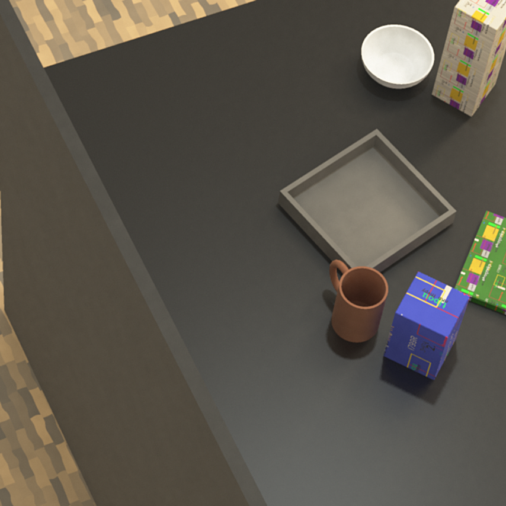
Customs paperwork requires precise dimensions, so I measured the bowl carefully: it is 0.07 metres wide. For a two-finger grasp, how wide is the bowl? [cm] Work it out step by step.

Actual span = 7.0 cm (given)
No estimate is needed, so the answer is 7.0 cm.
